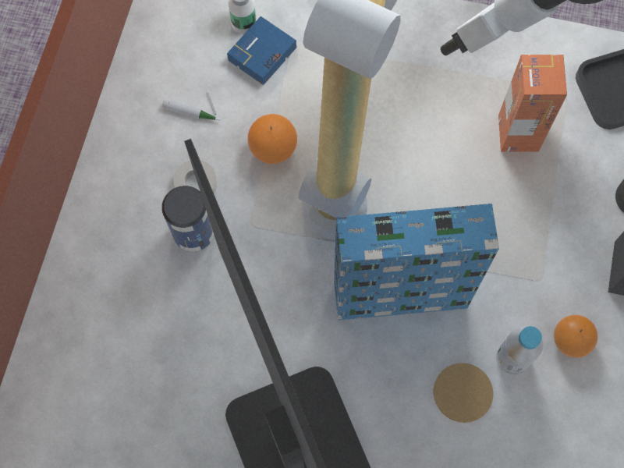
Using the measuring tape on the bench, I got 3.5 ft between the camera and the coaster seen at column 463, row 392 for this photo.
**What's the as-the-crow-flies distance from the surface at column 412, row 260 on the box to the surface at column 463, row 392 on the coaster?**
Approx. 0.7 ft

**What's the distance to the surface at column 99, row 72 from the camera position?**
Approx. 3.8 ft

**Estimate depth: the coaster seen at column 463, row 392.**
3.5 ft

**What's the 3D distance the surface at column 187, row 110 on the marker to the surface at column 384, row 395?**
Approx. 1.3 ft

